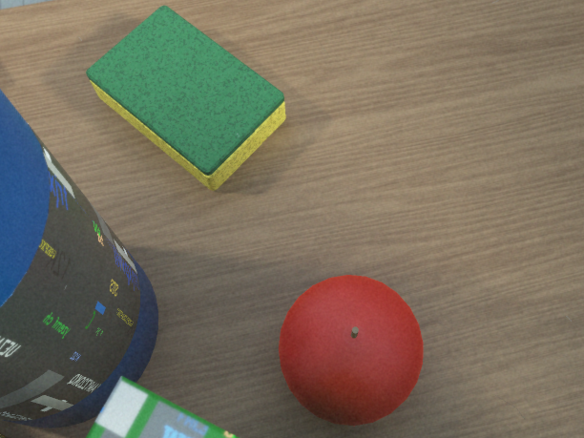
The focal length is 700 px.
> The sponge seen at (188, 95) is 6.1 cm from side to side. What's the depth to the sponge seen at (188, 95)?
35.9 cm
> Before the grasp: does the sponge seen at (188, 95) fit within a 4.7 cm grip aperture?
No
